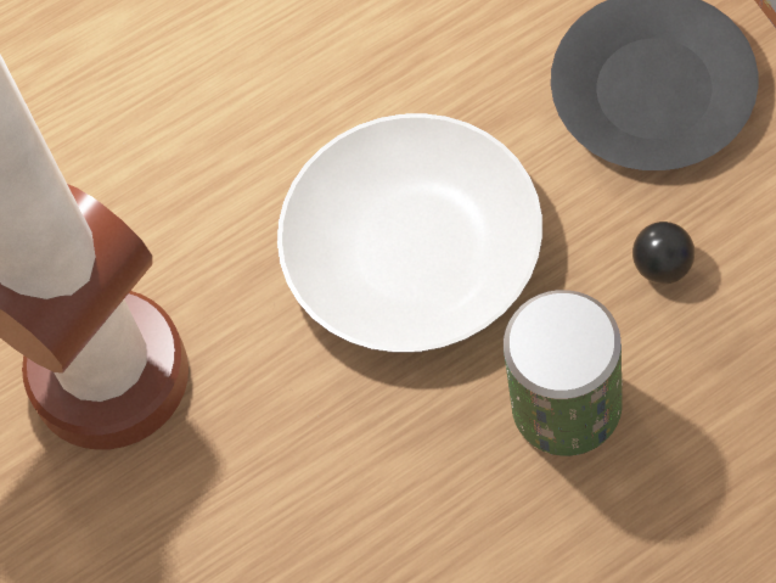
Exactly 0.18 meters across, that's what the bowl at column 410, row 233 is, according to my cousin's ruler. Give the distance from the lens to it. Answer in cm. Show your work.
Real size = 18.0 cm, as given
Edges: (285, 274), (534, 191)
Apparent size = sqrt((534 - 285)**2 + (274 - 191)**2) = 262 px
Focal length ~ 2280 px
Depth = focal length * real size / apparent size = 2280 * 18.0 / 262 = 156.6 cm
